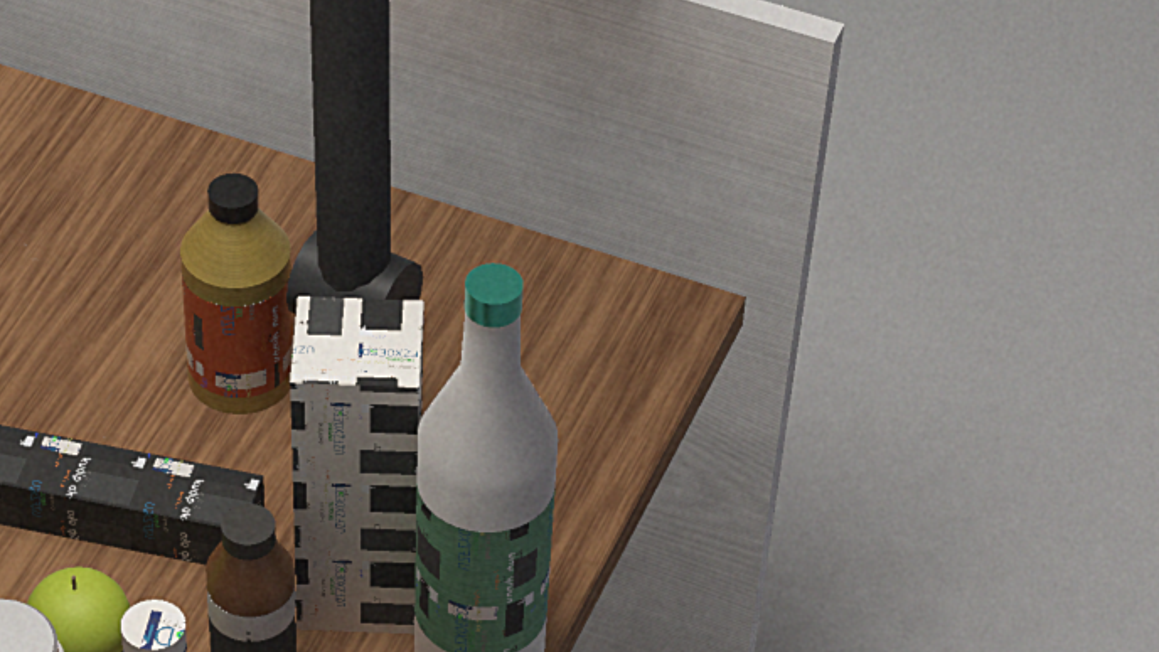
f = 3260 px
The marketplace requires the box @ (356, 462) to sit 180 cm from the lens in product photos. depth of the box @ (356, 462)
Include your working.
Actual span ≈ 6.9 cm
Edges: (292, 462), (417, 467)
Span in the image = √((417 - 292)² + (467 - 462)²) = 125 px
Depth = focal length × actual span / span in the image = 3260 × 6.9 / 125 = 180.0 cm
